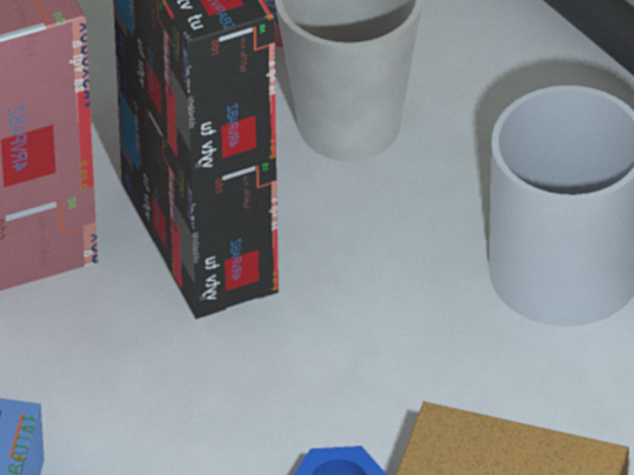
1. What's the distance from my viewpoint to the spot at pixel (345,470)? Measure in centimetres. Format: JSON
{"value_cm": 251}
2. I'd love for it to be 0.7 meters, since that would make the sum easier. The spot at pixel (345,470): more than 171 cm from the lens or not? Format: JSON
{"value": true}
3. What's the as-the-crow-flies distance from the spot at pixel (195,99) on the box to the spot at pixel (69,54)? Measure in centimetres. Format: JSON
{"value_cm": 6}
